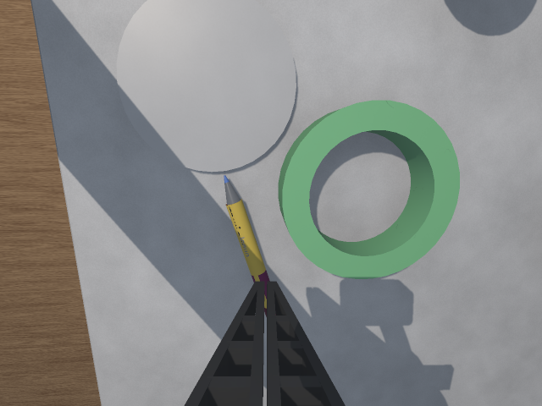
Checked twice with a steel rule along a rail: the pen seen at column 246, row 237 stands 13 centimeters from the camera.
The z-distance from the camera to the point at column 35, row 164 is 64 centimeters.
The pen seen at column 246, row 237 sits 13 centimeters from the camera.
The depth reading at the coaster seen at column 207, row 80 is 11.7 centimeters.
